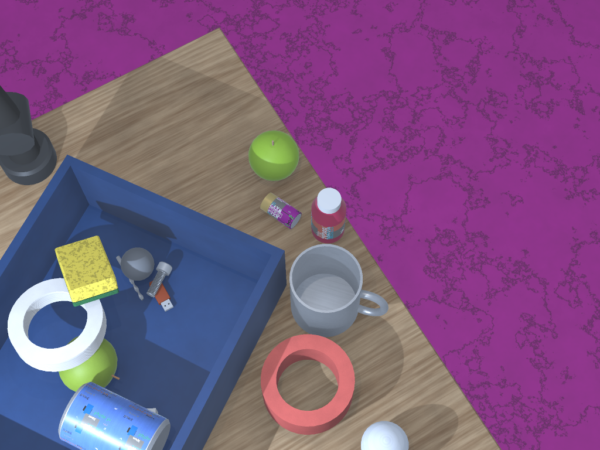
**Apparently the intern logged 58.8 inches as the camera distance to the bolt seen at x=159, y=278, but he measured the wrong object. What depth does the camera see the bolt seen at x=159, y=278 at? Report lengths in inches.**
50.9 inches

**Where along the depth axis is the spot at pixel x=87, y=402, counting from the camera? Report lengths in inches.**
45.2 inches

